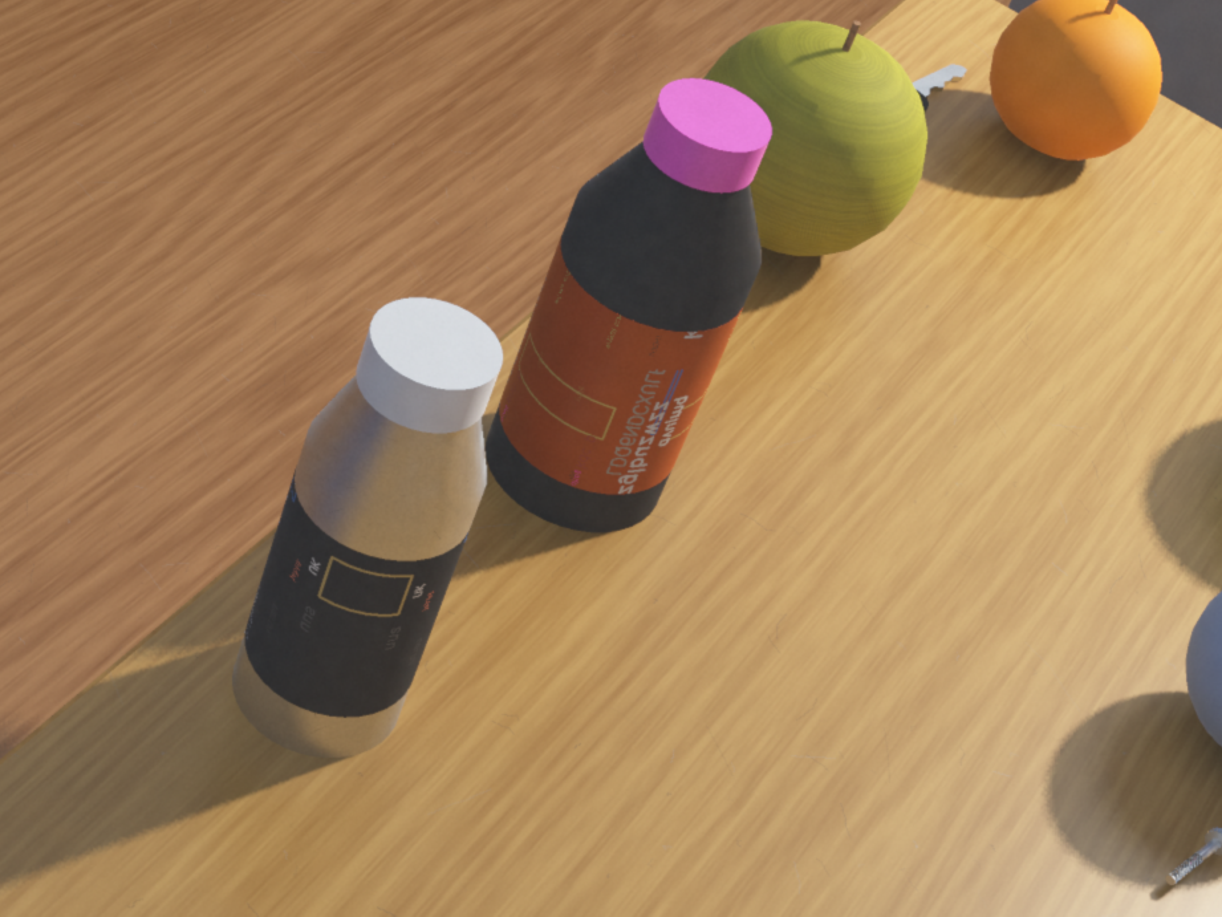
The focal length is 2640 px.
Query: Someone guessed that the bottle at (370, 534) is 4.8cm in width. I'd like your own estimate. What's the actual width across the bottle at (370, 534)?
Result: I'd estimate 4.1cm.
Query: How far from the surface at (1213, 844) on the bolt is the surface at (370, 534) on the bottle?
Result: Looks like 25.6cm.
